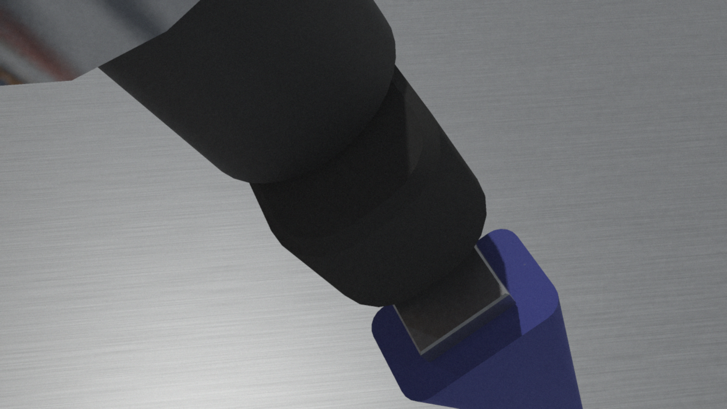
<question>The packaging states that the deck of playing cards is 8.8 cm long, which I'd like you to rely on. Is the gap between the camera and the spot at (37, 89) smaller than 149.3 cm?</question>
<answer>yes</answer>
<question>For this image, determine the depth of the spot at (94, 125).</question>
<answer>roughly 93.6 cm</answer>
